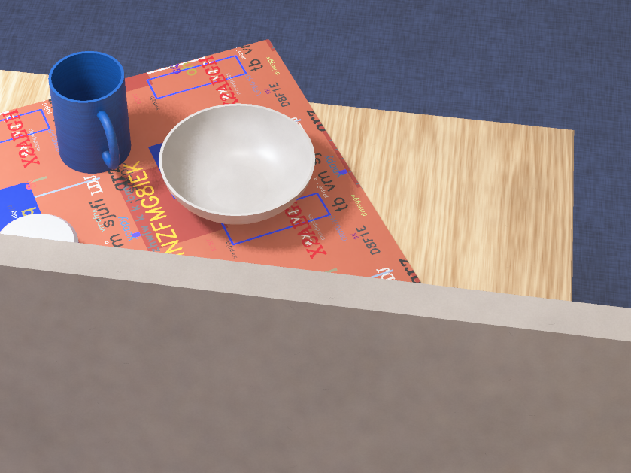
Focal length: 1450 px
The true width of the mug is 0.08 m.
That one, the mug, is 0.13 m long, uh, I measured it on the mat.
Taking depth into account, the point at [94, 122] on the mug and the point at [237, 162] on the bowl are 0.17 m apart.
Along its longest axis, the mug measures 0.13 m.
